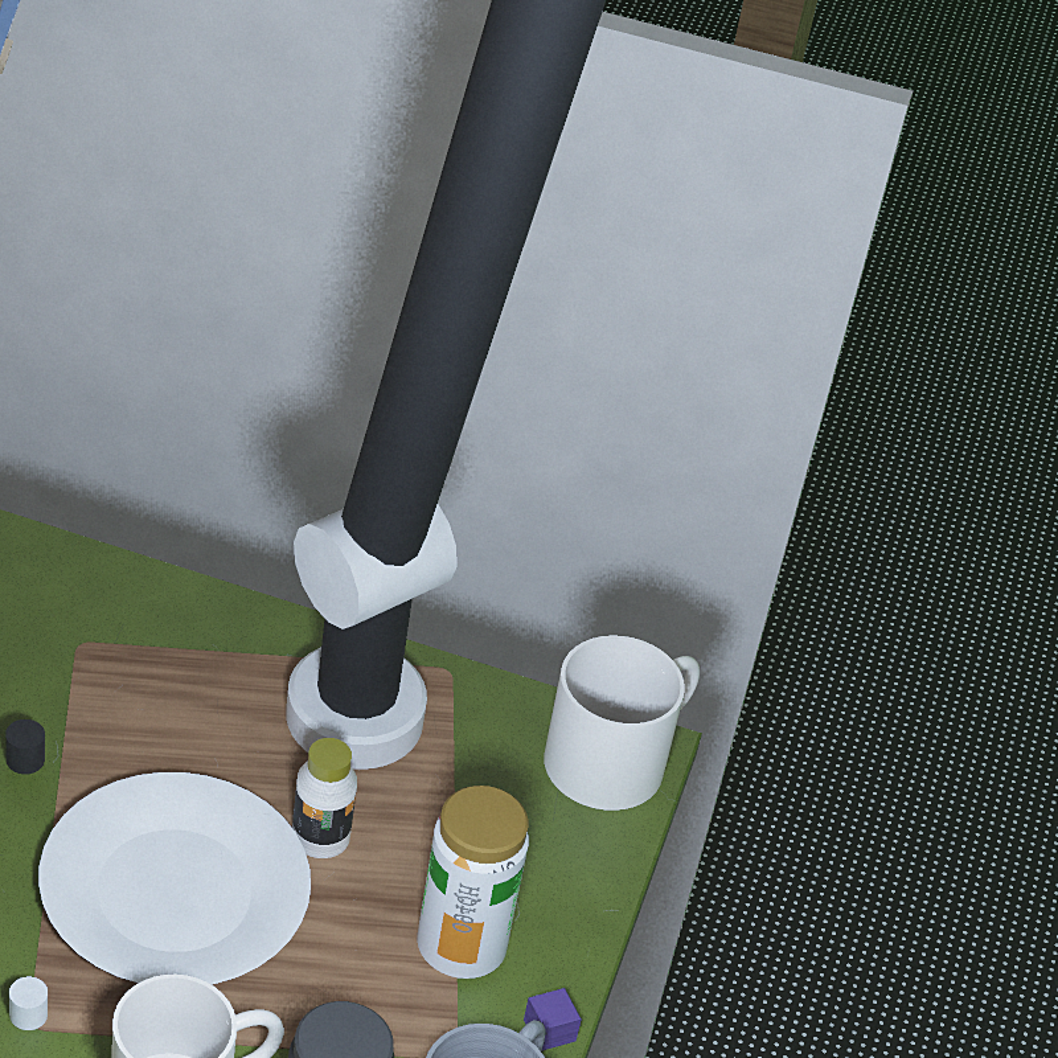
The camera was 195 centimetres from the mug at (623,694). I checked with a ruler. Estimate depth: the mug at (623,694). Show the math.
Depth: about 195.0 cm (from the question)
Answer: 195.0 cm
